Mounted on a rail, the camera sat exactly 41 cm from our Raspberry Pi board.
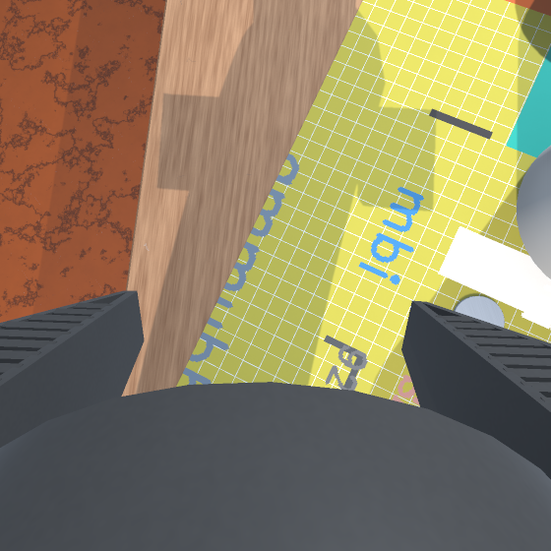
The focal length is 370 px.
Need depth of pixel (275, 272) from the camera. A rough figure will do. 20 cm
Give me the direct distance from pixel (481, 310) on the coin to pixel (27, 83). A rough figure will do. 156 cm
